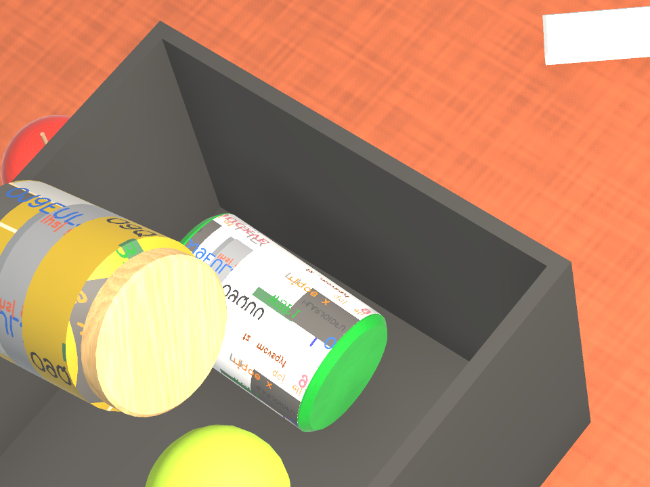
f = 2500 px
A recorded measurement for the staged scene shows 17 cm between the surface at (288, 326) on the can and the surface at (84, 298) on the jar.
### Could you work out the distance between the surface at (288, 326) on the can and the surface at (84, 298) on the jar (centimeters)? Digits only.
17

